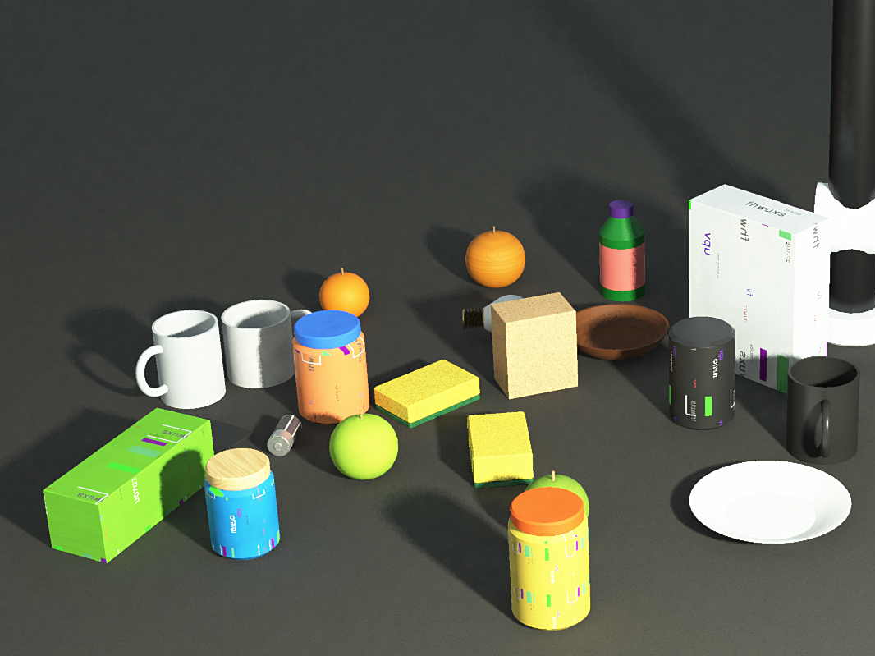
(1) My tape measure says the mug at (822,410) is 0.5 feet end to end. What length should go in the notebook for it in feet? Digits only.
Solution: 0.5
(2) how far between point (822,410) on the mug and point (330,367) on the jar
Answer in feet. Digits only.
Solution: 2.3
